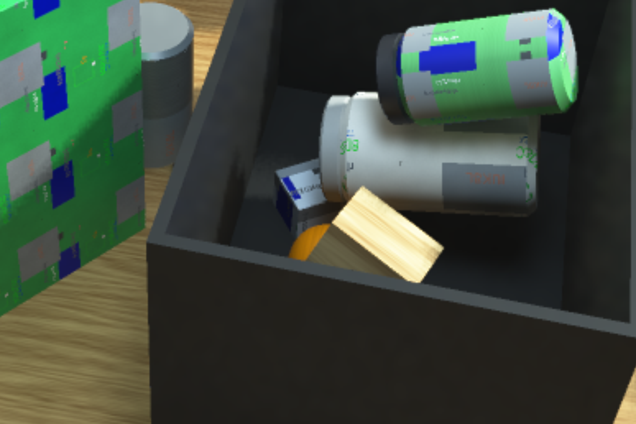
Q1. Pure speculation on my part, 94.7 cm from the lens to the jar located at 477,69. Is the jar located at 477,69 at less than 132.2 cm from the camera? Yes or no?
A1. yes

